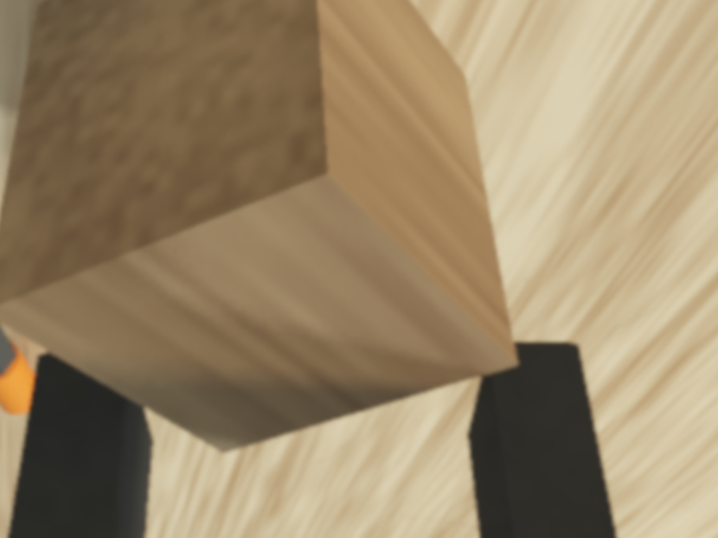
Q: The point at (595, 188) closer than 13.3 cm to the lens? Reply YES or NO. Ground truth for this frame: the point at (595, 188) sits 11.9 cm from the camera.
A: YES
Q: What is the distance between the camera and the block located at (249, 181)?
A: 6.7 cm
